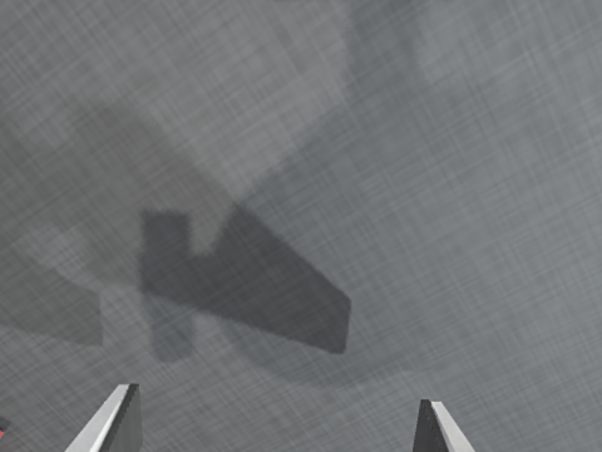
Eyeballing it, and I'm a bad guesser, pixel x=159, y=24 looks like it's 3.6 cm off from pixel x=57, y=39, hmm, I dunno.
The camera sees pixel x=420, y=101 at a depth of 11.4 cm.
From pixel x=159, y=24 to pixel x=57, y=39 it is 2.3 cm.
